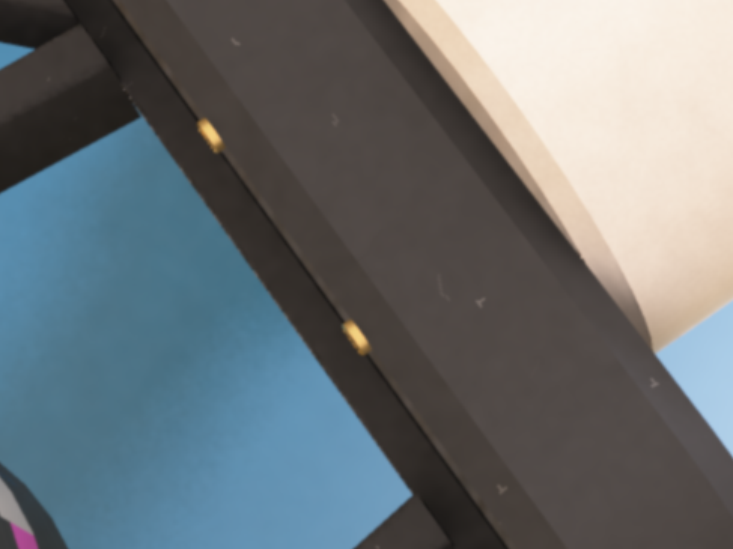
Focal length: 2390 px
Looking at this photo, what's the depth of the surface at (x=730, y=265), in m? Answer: I'd say 0.316 m.
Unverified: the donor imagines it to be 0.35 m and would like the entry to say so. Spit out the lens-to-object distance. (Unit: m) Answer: I'd say 0.316 m.
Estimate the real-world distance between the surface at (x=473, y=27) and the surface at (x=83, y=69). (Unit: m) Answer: I get 0.06 m.
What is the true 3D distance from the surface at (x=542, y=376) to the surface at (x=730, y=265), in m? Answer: 0.033 m
